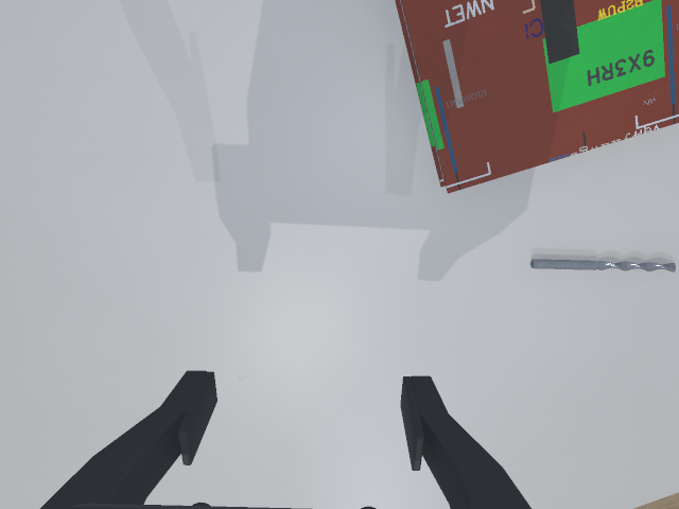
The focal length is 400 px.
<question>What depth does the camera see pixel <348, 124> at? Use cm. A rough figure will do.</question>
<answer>I'd say 16 cm.</answer>
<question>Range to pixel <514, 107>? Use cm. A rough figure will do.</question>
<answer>Roughly 14 cm.</answer>
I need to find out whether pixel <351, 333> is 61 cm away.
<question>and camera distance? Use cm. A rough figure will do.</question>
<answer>19 cm, roughly.</answer>
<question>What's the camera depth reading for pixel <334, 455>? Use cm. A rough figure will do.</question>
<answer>It's roughly 21 cm from the lens.</answer>
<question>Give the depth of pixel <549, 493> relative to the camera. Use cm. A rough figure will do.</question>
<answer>The camera is 22 cm from pixel <549, 493>.</answer>
